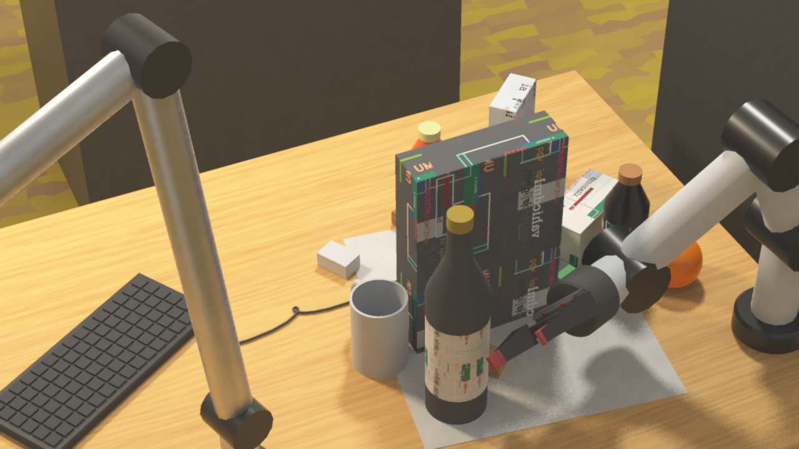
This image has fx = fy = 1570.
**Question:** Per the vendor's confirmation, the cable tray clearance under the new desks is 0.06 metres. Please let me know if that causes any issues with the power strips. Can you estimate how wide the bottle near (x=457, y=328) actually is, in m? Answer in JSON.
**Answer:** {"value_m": 0.07}

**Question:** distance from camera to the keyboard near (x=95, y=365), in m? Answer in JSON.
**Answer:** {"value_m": 1.96}

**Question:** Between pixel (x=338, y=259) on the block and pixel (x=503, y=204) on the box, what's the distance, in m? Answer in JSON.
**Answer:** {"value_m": 0.3}

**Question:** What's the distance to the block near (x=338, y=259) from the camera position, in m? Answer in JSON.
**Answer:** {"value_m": 2.09}

